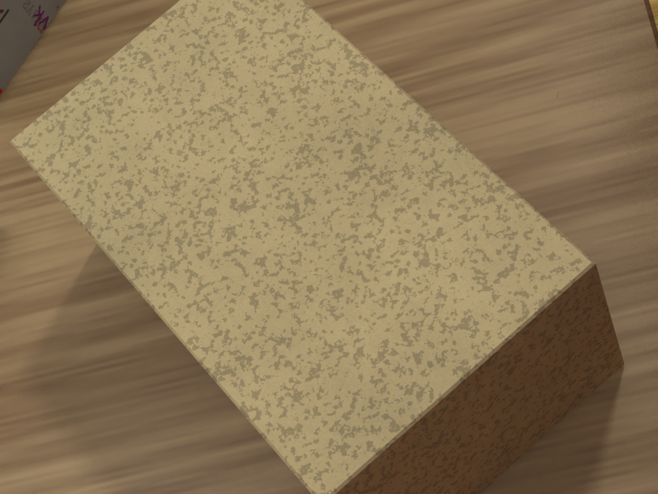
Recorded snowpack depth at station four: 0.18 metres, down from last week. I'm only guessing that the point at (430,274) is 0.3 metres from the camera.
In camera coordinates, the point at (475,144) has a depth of 0.59 metres.
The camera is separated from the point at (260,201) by 0.51 metres.
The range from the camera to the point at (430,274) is 0.48 metres.
